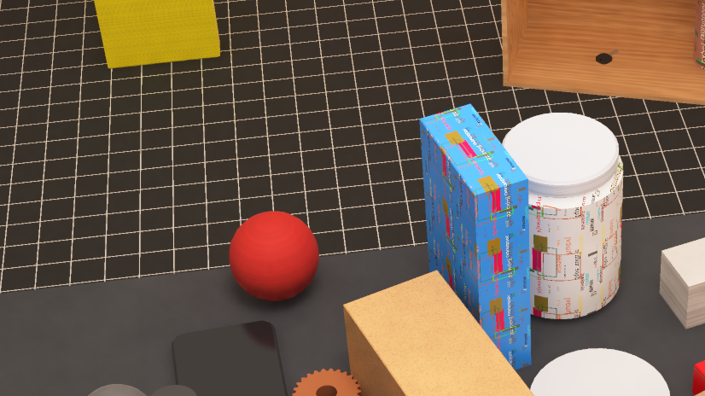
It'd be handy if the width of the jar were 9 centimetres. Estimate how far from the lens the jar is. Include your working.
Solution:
Real span ≈ 6.8 cm
Edge pixels: (529, 221), (621, 205)
Span in the image = √((621 − 529)² + (221 − 205)²) = 93 px
Focal length ≈ 1750 px
Distance = focal length × real span ÷ span in the image = 1750 × 6.8 ÷ 93 = 128.0 cm
